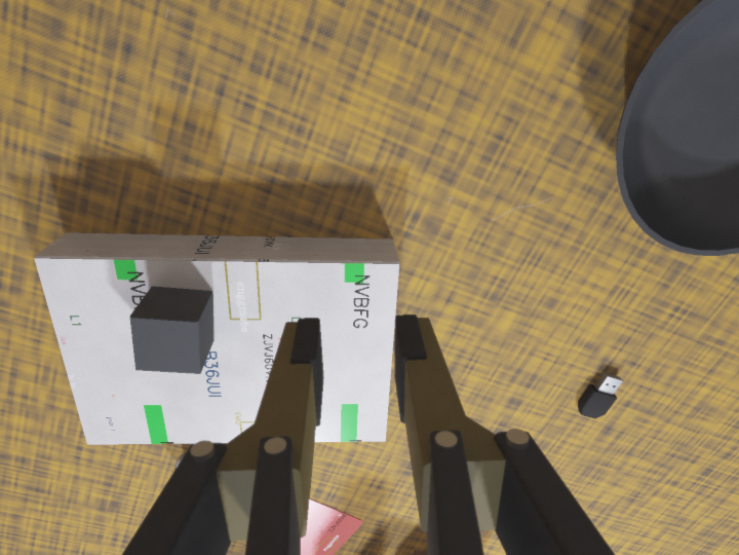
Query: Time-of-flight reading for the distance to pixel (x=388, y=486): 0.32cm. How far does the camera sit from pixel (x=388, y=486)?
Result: 0.32cm can't be right. It looks like about 34.9cm.
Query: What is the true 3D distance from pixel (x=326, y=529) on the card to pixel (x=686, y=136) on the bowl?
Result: 34.4cm
